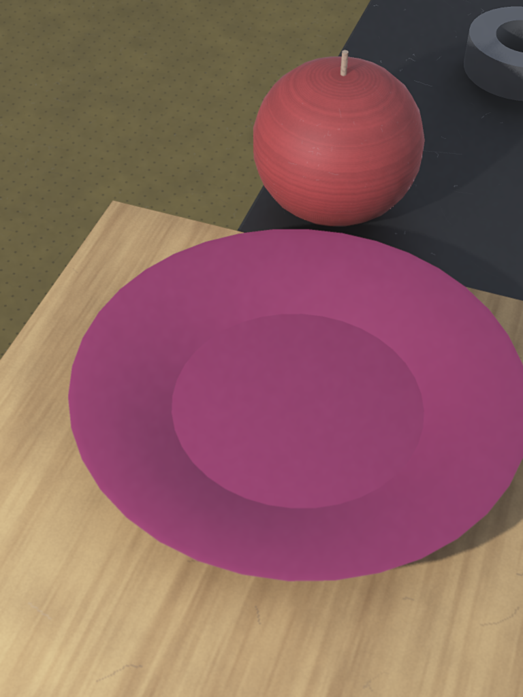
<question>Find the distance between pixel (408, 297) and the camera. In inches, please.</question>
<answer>16.6 inches</answer>
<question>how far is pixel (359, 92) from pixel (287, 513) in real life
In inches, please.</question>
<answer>6.8 inches</answer>
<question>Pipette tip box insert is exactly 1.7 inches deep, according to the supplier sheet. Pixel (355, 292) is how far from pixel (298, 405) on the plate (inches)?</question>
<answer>2.3 inches</answer>
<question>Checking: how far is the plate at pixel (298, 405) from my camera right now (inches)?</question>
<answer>15.5 inches</answer>
